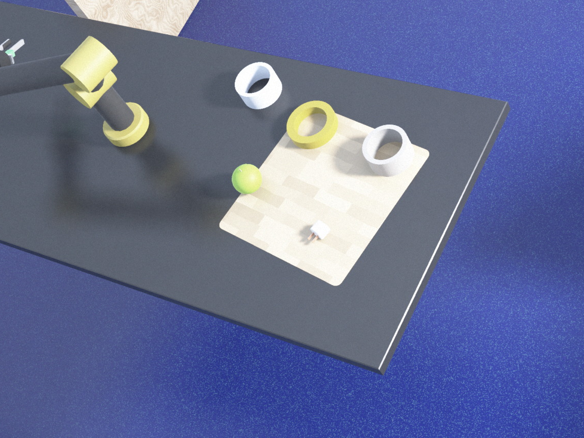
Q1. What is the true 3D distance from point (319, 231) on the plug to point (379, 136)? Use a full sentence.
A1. Taking depth into account, point (319, 231) on the plug and point (379, 136) are 0.24 m apart.

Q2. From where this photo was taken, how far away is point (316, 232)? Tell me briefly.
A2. Measured from the camera, point (316, 232) is 2.47 m away.

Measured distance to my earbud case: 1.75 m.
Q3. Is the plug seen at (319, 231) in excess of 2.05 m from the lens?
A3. yes

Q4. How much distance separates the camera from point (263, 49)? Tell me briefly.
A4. Point (263, 49) is at a depth of 3.92 m.

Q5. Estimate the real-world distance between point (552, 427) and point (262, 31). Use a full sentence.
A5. A string stretched from point (552, 427) to point (262, 31) would measure 1.69 m.

